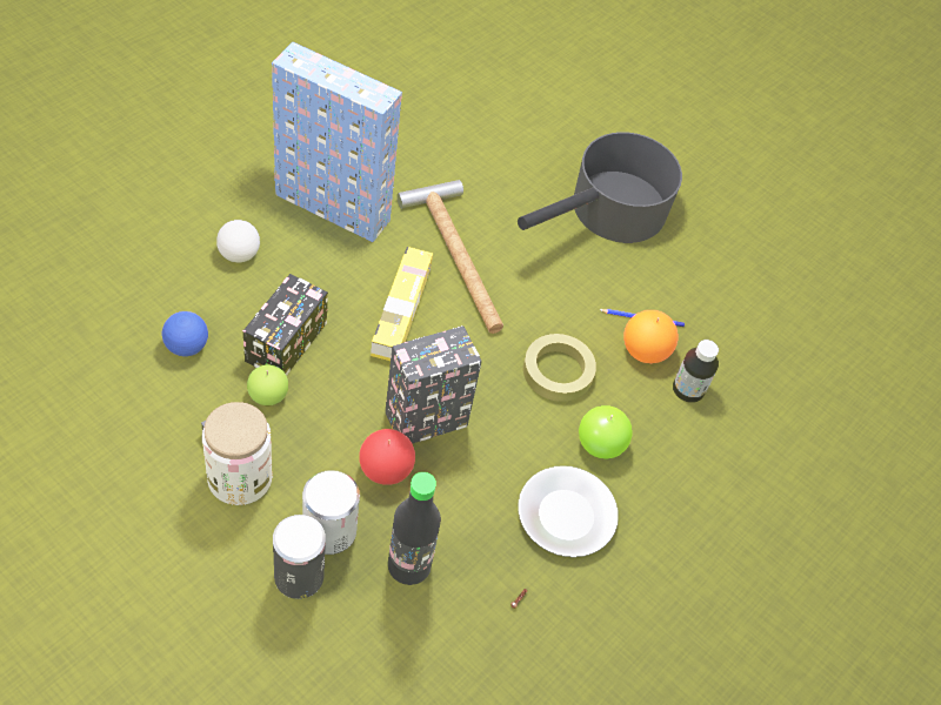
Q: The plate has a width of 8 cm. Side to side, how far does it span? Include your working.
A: Real size = 8.0 cm (as stated)
Answer: 8.0 cm
